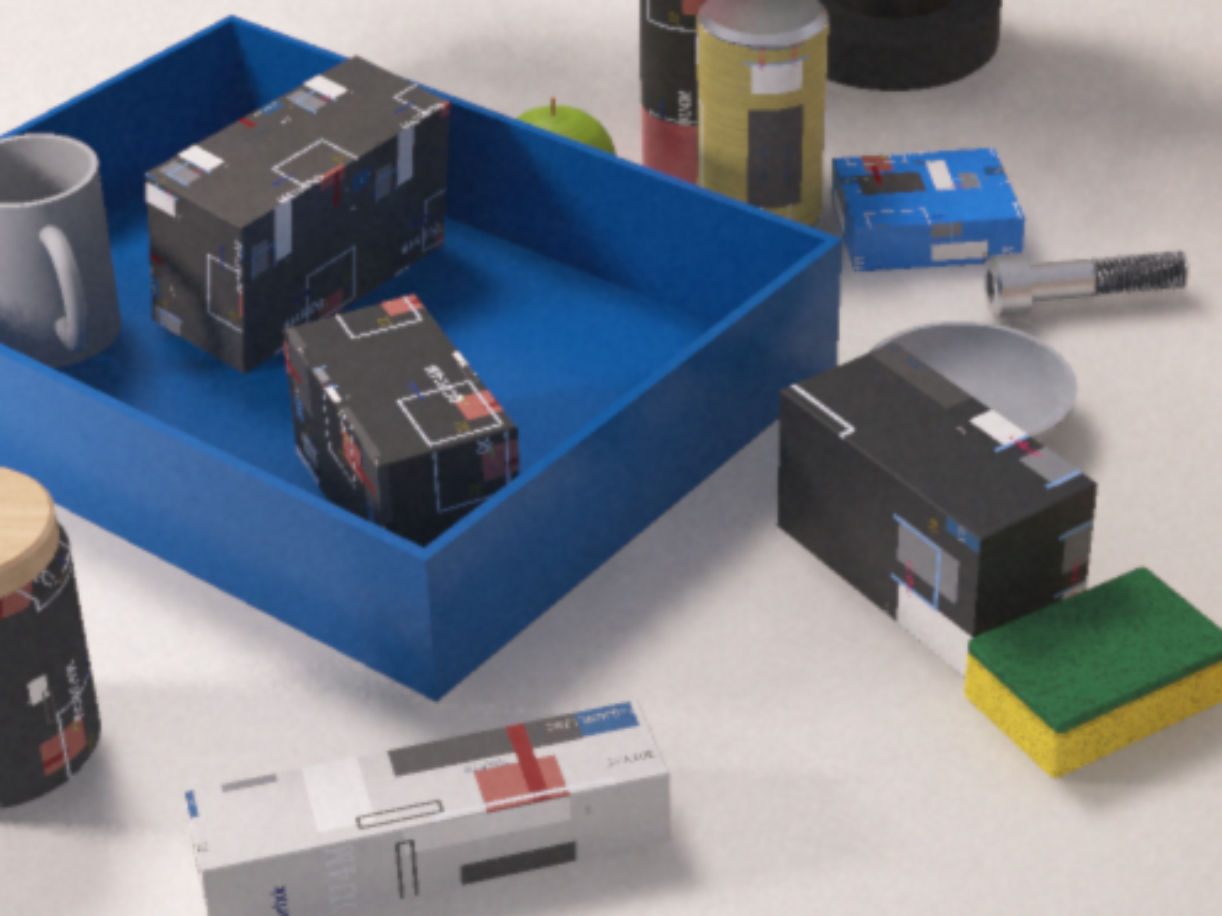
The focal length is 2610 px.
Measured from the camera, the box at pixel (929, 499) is 42 in away.
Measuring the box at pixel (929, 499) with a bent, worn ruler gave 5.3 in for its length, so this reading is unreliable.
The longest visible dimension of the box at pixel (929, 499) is 5.8 in.
